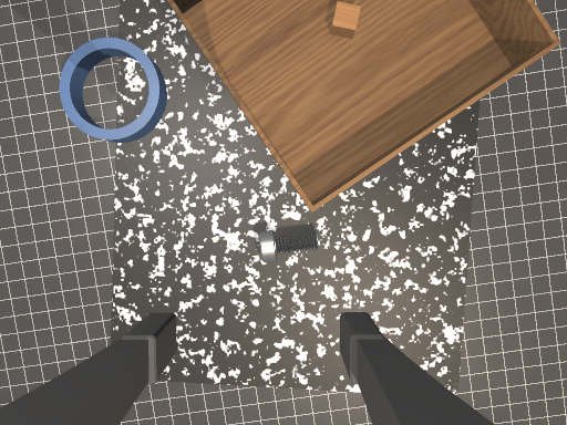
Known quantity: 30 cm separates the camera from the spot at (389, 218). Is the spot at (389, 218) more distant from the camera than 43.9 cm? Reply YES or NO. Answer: NO.
